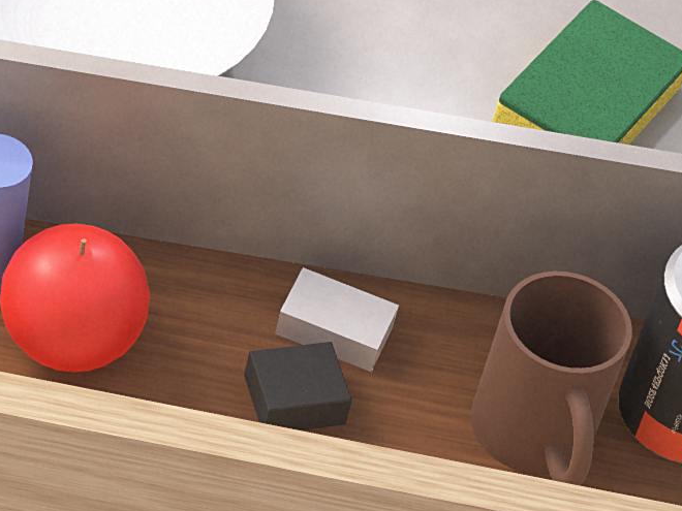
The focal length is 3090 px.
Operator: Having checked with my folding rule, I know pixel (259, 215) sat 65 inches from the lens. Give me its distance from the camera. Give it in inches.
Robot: 65 inches
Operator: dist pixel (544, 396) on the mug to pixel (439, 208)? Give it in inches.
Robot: 5 inches
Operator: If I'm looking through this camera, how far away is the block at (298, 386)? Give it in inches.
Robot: 63 inches
